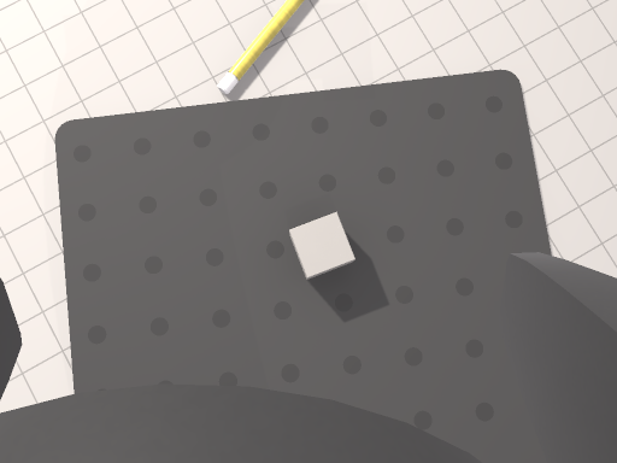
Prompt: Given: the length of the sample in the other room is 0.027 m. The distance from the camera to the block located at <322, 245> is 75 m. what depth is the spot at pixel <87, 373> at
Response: 0.322 m

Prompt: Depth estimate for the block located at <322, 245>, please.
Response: About 0.305 m, going by the photo. Is 75 m a typo?

